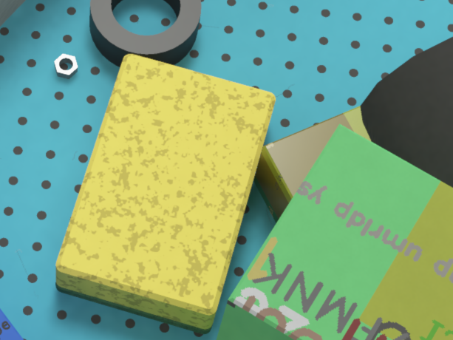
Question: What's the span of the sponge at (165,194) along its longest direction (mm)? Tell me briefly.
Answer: The true length of the sponge at (165,194), not its pixel size, is 110 mm.

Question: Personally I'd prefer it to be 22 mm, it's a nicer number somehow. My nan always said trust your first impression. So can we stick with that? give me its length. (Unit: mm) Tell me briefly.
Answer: The span of the sponge at (165,194) along its longest direction is 110 mm.

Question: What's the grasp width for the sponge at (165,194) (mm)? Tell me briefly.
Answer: In reality, the sponge at (165,194) is 69 mm wide.

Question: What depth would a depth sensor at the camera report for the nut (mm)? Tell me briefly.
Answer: Along the camera's viewing axis, the nut is 784 mm out.

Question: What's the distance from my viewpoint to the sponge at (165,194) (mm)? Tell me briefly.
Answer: The distance between the lens and the sponge at (165,194) is 727 mm.

